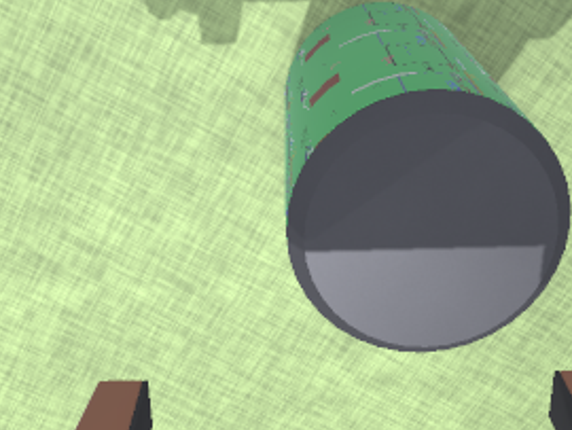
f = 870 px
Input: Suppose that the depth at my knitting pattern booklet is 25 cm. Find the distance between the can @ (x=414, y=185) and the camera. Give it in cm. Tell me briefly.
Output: Roughly 19.1 centimetres.
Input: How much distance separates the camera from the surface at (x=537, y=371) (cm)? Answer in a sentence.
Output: It's about 35.3 centimetres away.
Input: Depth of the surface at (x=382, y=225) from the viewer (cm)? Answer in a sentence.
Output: The camera is 19.4 centimetres from the surface at (x=382, y=225).
